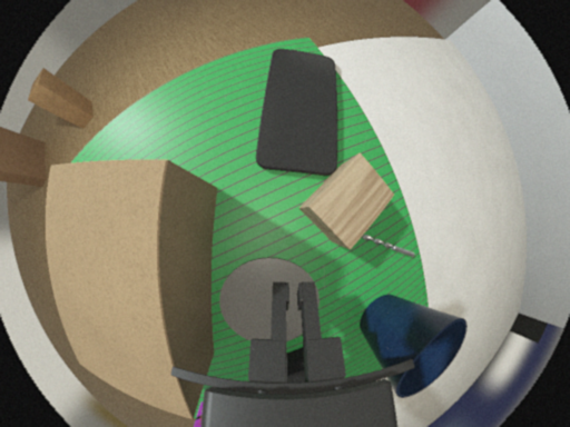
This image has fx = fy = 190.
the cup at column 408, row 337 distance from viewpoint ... 9.7 centimeters
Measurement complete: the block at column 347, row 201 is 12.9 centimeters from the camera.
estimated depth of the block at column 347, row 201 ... 12.9 centimeters
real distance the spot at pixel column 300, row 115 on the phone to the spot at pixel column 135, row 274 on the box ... 17.3 centimeters
